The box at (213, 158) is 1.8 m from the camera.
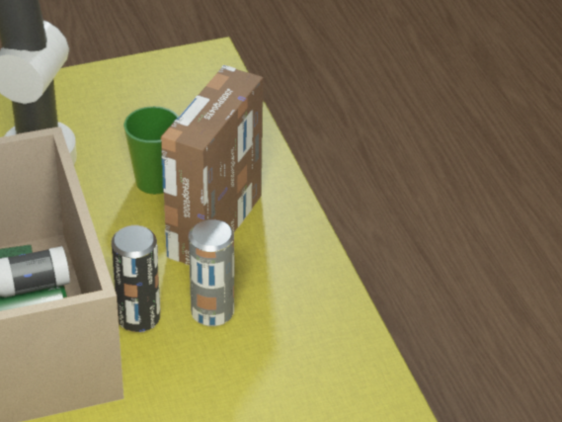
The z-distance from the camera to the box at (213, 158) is 1.8 m.
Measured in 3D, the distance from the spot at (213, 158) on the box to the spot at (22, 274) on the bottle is 0.27 m.
